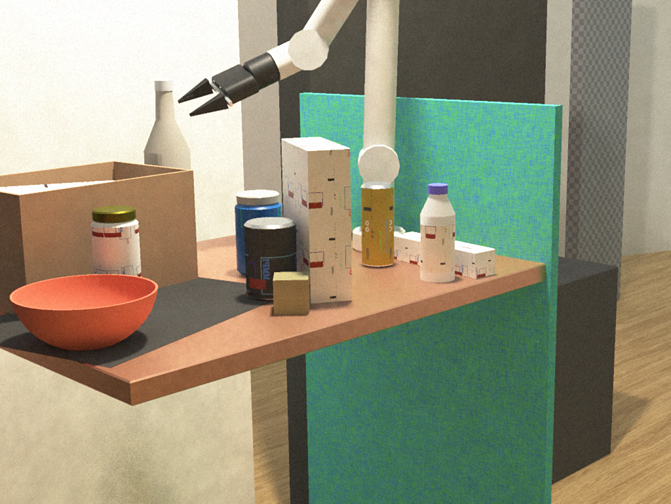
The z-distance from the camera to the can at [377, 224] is 5 ft.
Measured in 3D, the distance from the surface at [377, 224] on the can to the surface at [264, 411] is 6 ft.
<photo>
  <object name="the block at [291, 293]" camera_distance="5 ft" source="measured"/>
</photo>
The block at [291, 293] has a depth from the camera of 5 ft.
